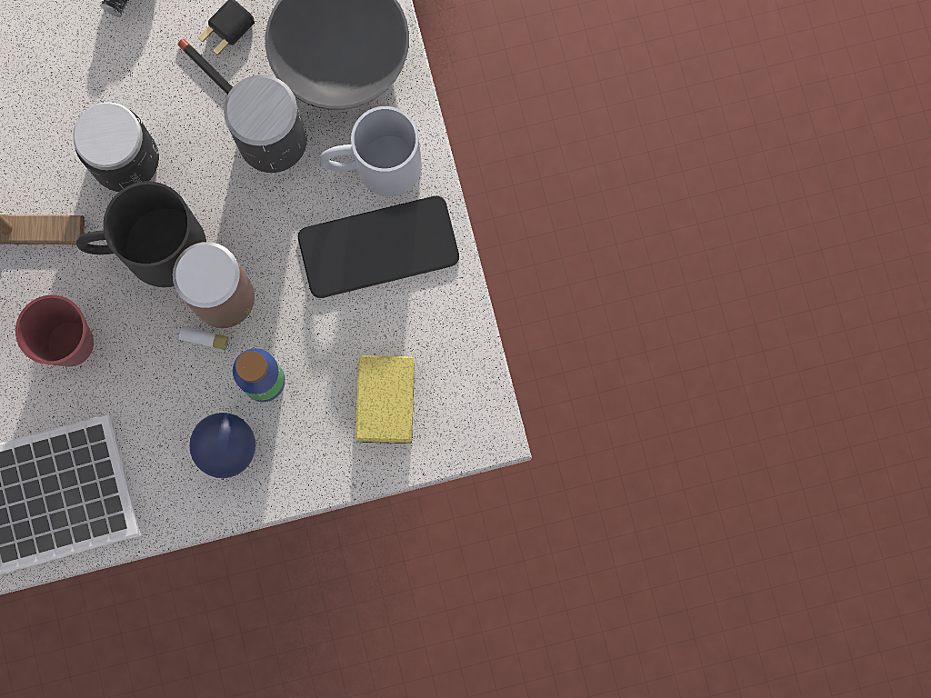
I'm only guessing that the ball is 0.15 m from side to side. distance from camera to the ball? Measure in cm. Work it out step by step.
Actual size ≈ 6.5 cm
Opposite edges: (189, 445), (255, 445)
Size in pixels = 255 - 189 = 66 px
Focal length ≈ 1680 px
Distance from the camera = focal length × actual size / size in pixels = 1680 × 6.5 / 66 = 165.5 cm
